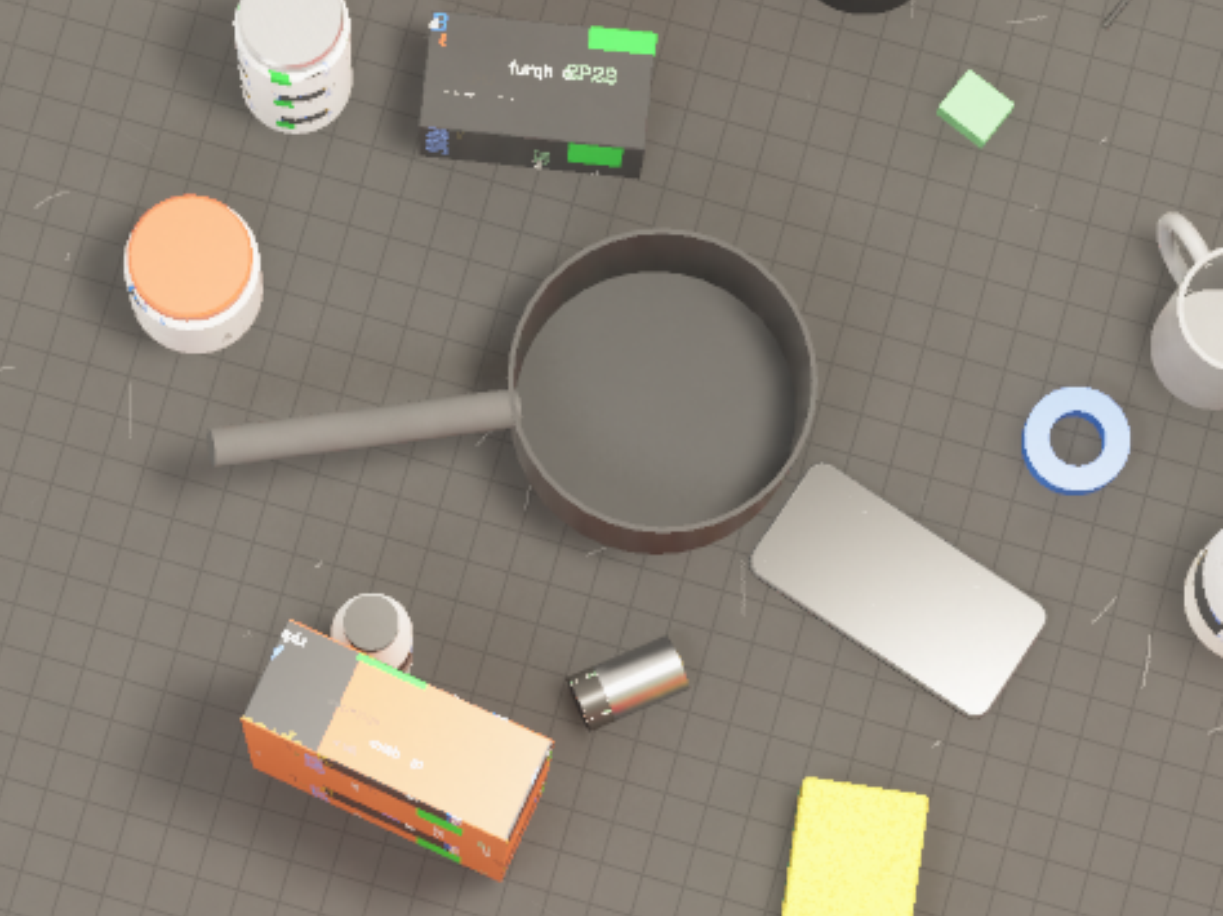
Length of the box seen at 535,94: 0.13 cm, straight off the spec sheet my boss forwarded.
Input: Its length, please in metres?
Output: Roughly 0.13 m. The 0.13 cm figure must have the wrong number or unit.
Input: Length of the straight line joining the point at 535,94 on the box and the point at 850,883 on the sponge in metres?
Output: 0.47 m
